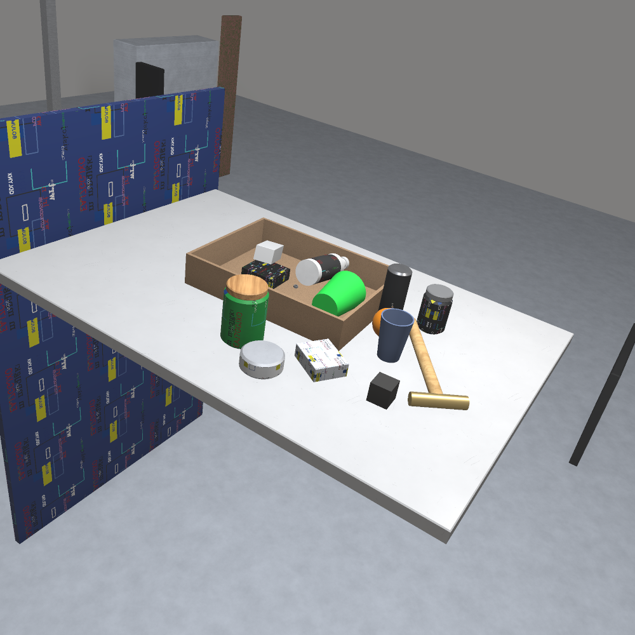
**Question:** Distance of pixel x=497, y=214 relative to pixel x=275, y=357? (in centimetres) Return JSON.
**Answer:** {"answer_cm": 398.5}

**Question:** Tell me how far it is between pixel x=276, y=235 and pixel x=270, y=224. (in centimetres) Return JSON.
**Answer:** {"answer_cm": 3.1}

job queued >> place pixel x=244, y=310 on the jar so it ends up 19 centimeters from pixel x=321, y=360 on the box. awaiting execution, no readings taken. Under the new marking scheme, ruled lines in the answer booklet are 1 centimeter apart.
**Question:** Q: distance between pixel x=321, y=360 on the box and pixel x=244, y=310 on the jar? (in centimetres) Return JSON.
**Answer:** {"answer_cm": 17.4}

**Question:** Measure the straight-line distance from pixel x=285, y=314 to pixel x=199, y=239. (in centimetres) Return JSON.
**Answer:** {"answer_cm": 44.3}

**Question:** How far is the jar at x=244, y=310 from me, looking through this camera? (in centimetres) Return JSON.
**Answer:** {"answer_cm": 121.2}

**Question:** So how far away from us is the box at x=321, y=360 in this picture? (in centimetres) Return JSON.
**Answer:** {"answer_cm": 121.9}

